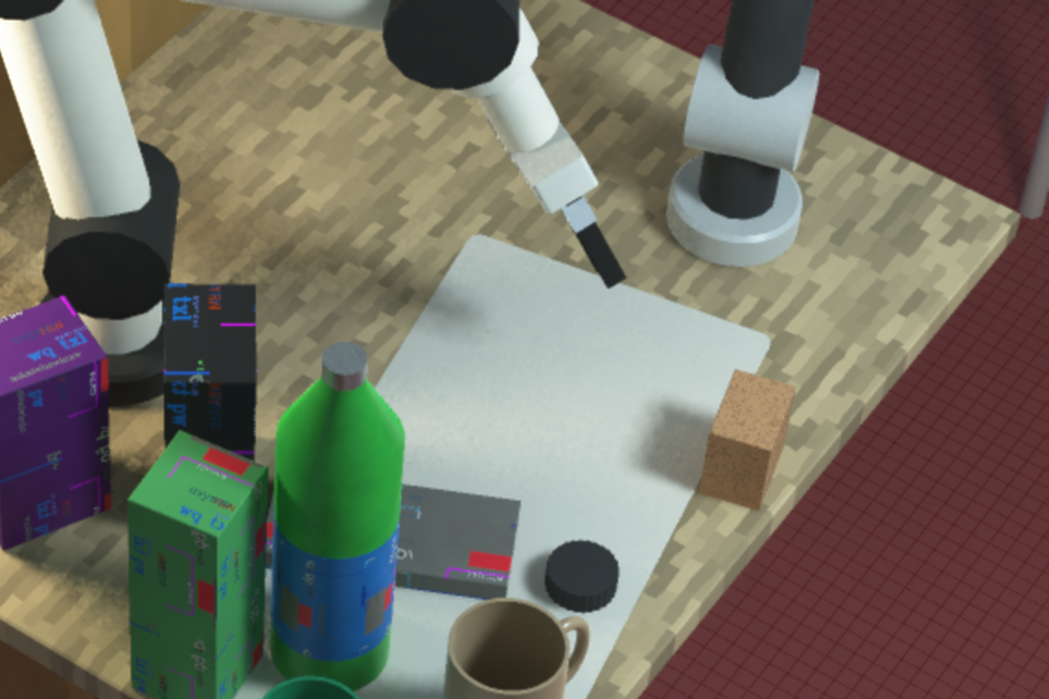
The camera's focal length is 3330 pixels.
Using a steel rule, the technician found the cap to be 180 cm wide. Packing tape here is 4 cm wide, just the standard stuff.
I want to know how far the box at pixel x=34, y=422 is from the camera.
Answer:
239 cm
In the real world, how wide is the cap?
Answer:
About 5 cm, going by the photo. Is 180 cm a typo?
